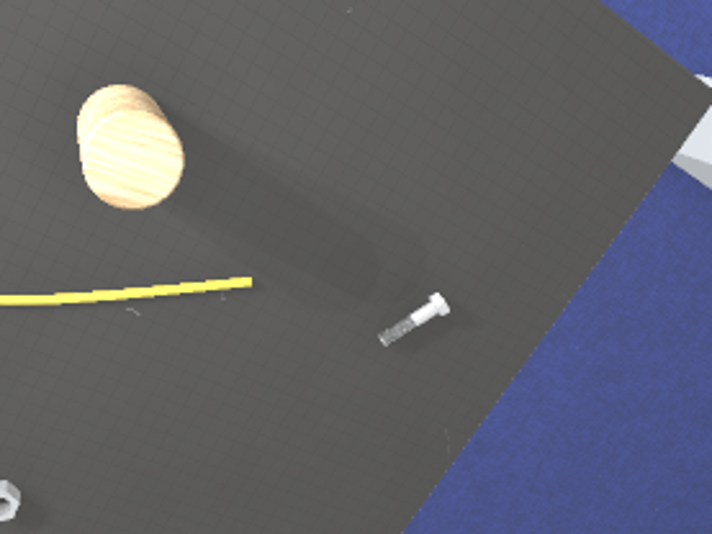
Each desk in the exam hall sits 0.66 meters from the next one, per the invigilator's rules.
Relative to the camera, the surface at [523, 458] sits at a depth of 1.68 meters.
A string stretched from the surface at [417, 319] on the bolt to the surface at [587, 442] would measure 1.4 meters.
